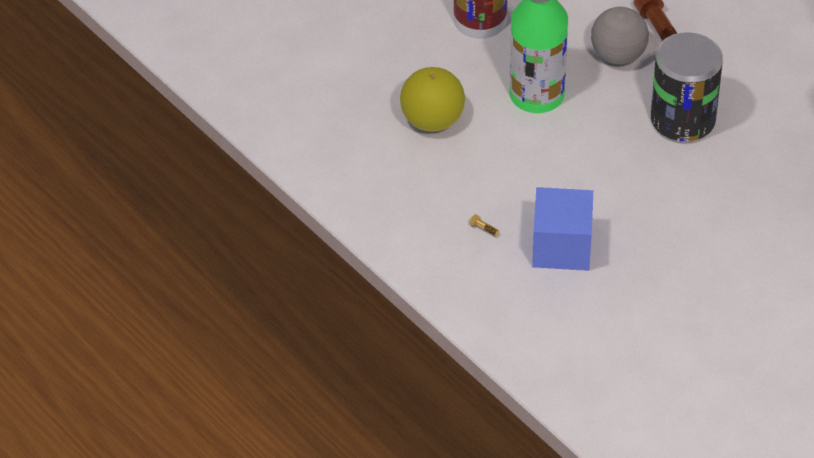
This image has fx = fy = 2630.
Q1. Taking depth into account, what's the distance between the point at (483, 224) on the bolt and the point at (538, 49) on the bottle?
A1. 0.21 meters

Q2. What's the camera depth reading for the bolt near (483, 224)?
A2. 2.88 meters

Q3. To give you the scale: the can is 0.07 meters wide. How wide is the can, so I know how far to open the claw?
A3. 0.07 meters

